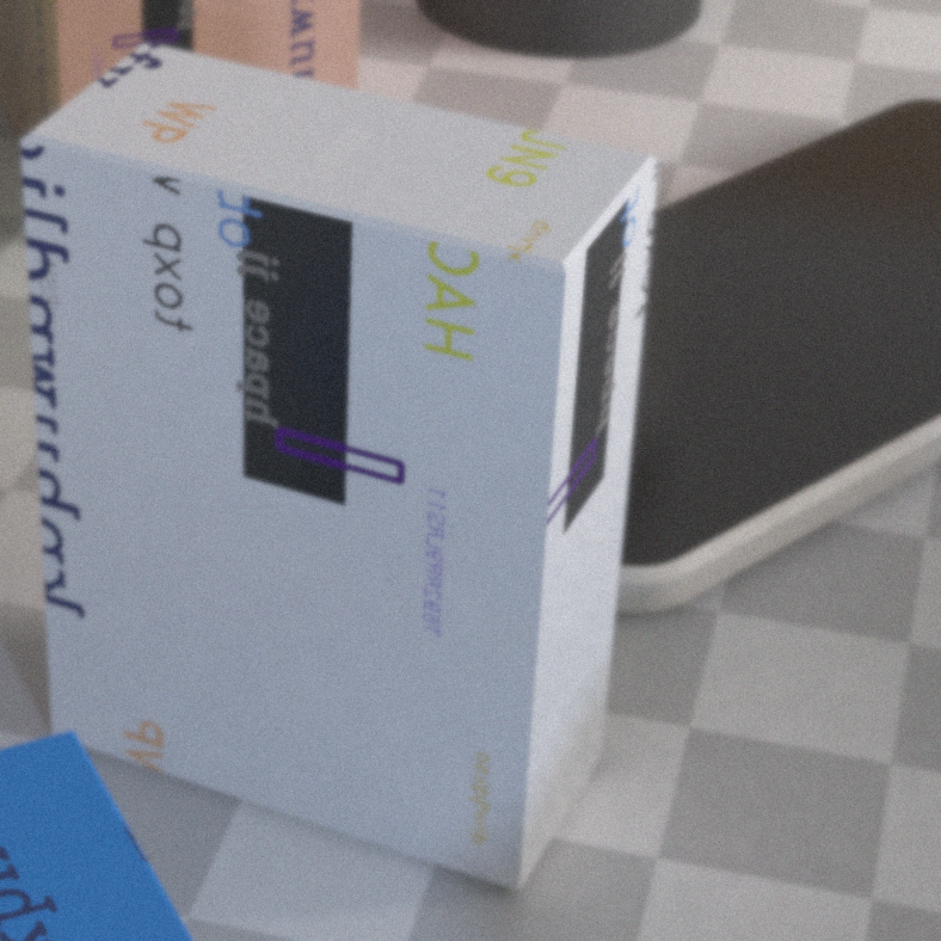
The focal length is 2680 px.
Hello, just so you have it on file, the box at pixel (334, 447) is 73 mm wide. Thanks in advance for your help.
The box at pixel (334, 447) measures 73 mm across.
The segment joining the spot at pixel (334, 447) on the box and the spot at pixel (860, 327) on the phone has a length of 153 mm.
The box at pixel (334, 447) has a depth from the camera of 313 mm.
